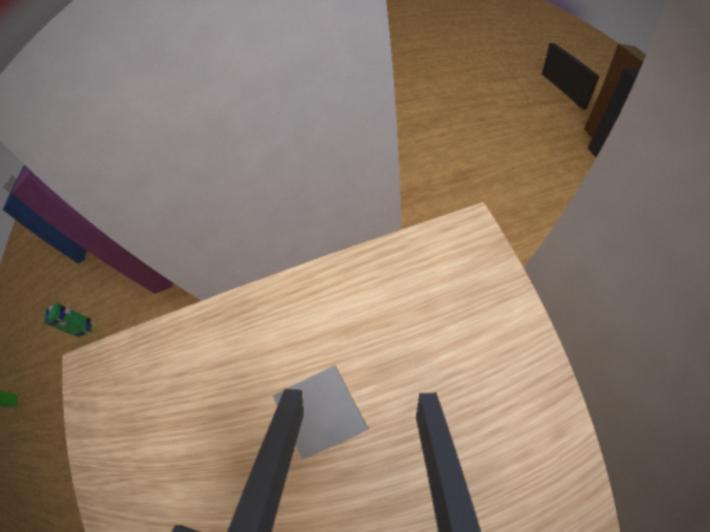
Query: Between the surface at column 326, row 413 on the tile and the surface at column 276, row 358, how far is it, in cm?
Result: around 8.3 cm
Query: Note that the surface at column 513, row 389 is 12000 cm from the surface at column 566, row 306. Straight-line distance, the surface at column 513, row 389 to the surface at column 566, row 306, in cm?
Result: About 45.3 cm, going by the photo. Is 12000 cm a typo?
